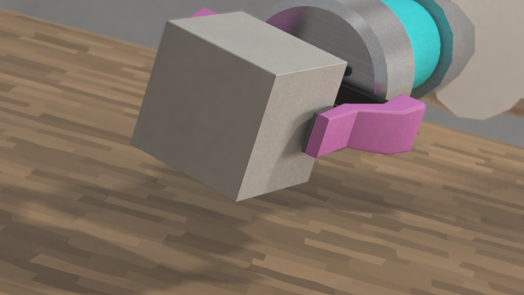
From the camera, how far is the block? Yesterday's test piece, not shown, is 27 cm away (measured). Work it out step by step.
True span ≈ 7.1 cm
Edges: (150, 76), (308, 129)
Span in pixels = sqrt((308 - 150)^2 + (129 - 76)^2) = 167 px
Focal length ≈ 1770 px
Depth = focal length * true span / span in pixels = 1770 * 7.1 / 167 = 75.3 cm
